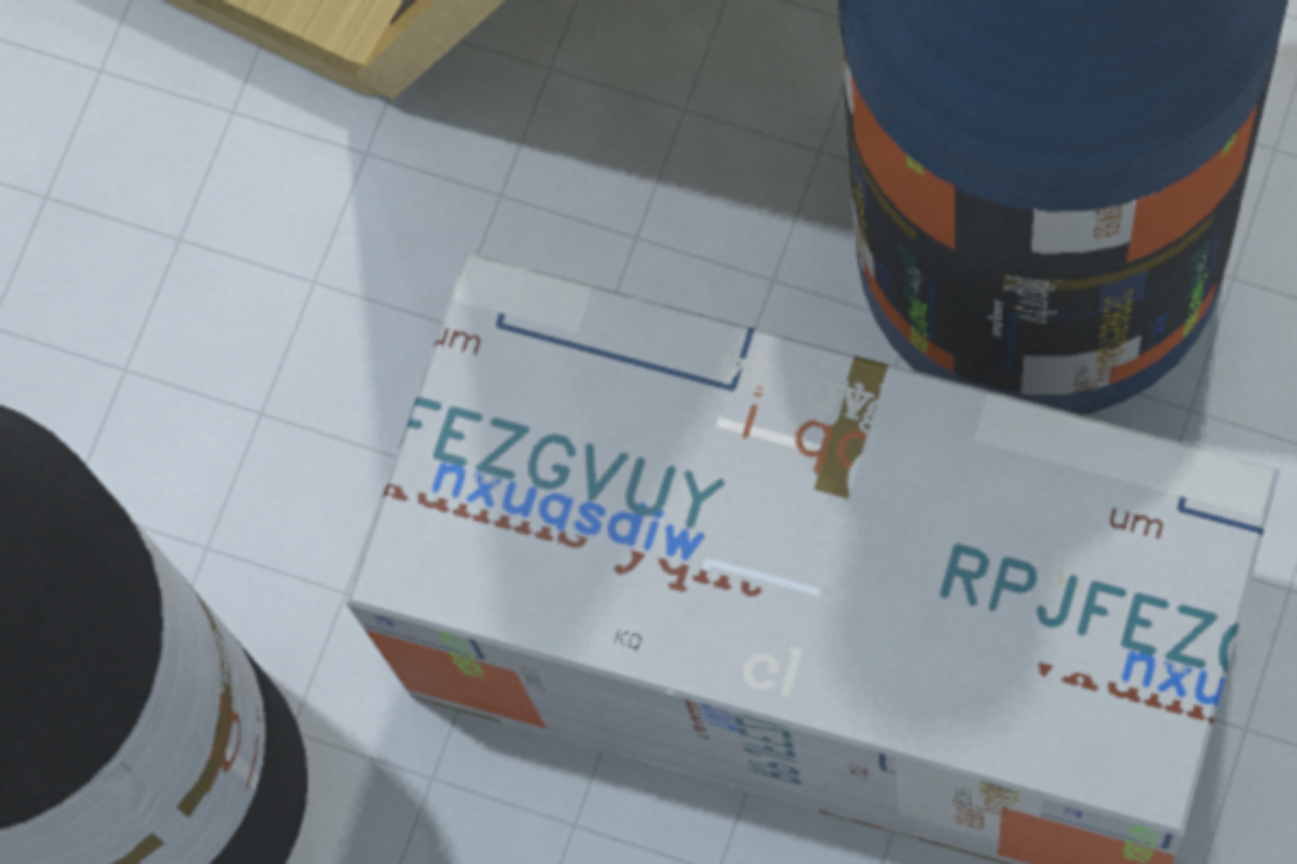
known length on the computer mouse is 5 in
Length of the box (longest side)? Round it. ~5 in.
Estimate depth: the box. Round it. ~21 in.
